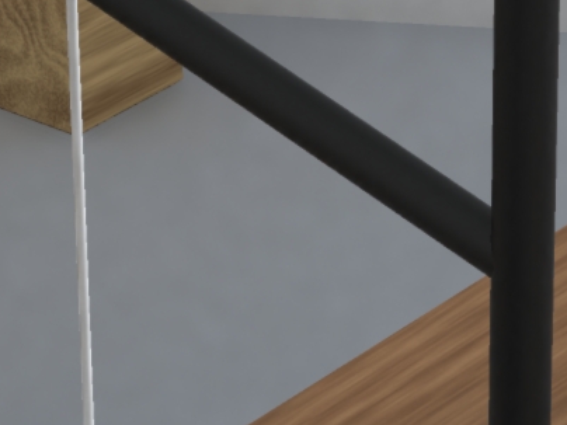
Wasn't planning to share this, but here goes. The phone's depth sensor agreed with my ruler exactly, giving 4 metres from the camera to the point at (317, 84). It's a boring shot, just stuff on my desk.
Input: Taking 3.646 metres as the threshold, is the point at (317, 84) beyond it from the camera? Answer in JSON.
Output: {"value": true}
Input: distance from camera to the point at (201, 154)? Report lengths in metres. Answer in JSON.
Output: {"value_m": 3.873}
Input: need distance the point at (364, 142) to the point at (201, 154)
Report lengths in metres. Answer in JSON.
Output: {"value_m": 3.175}
